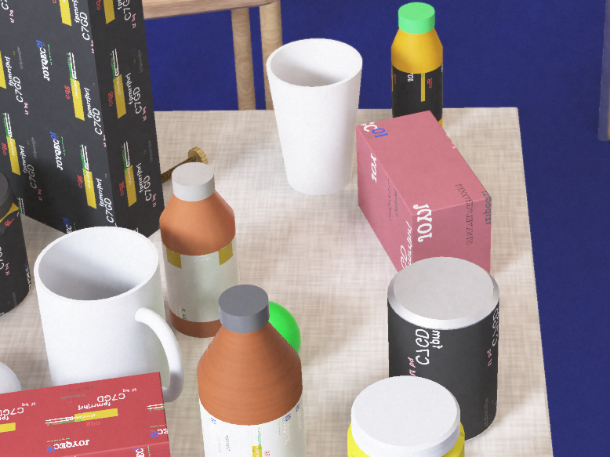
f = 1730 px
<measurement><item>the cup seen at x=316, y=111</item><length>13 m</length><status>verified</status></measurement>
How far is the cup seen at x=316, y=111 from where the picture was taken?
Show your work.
13 m can't be right, so I'll go by the picture.
Real size ≈ 12.8 cm
Edges: (314, 38), (314, 194)
Size in the image = 194 - 38 = 156 px
Depth = focal length * real size / size in the image = 1730 * 12.8 / 156 = 141.9 cm
